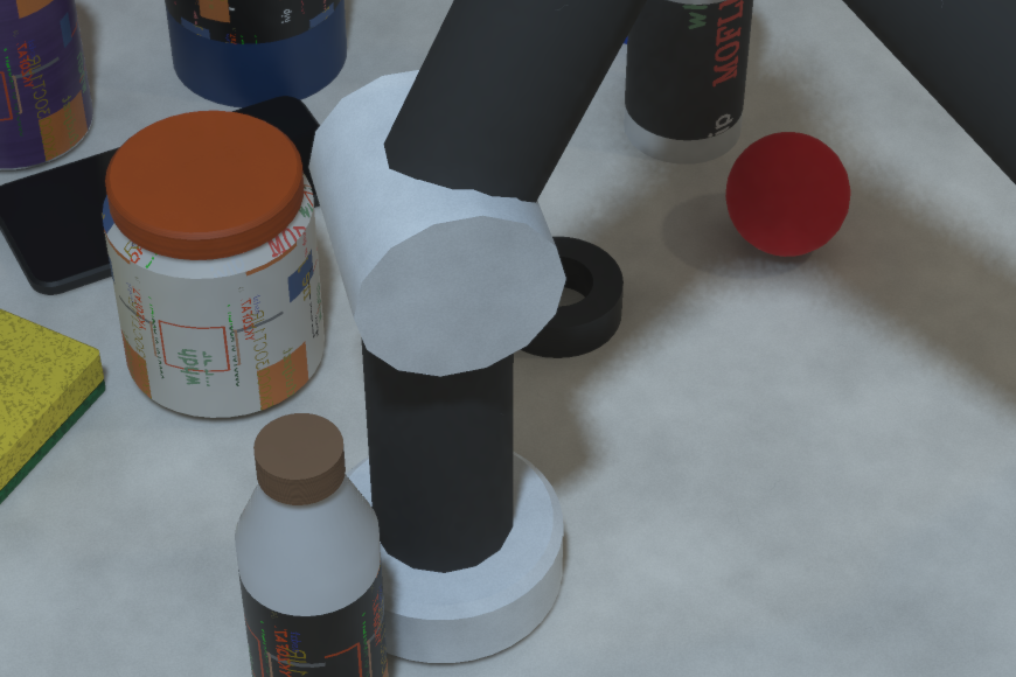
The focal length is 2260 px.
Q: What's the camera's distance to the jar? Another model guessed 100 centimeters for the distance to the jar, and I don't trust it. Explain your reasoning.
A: Actual span: about 8.4 cm
Edge pixels: (112, 278), (317, 249)
Span in the image = sqrt((317 - 112)^2 + (278 - 249)^2) = 207 px
Depth = focal length * actual span / span in the image = 2260 * 8.4 / 207 = 91.7 cm
